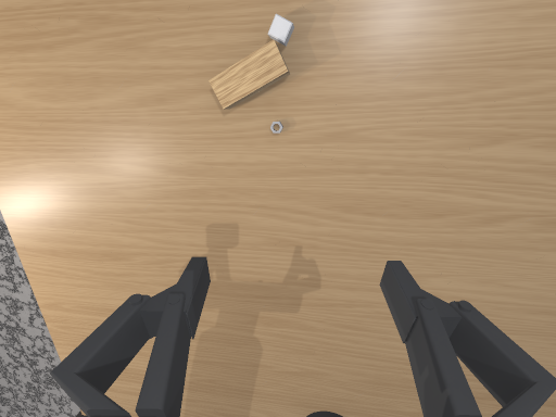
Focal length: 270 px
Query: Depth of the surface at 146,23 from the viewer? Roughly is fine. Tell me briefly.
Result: The camera is separated from the surface at 146,23 by 30 cm.
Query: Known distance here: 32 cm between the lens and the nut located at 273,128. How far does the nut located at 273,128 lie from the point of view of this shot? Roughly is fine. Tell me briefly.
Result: Seen from the camera, the nut located at 273,128 lies at a depth of 32 cm.
